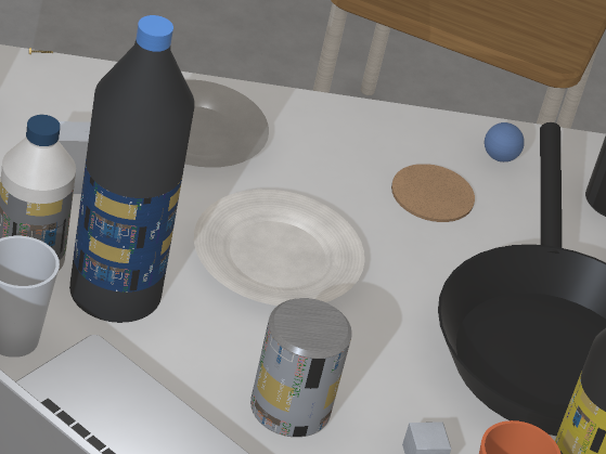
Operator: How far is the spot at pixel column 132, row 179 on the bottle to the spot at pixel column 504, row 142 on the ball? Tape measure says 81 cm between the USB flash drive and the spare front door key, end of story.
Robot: About 52 cm.
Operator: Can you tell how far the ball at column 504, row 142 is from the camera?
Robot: About 206 cm.
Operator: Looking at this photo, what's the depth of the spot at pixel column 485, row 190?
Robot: About 205 cm.
